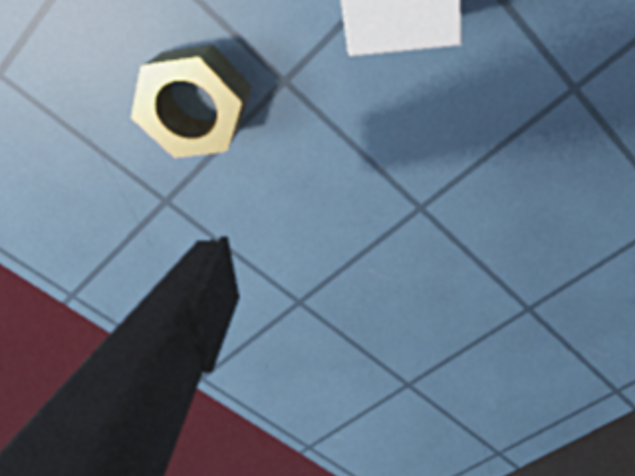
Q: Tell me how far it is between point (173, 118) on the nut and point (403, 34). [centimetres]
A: 7.1 cm
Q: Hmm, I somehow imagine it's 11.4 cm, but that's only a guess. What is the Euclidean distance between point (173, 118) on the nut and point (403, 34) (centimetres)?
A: 7.1 cm
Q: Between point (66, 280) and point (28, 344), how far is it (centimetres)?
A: 156.6 cm
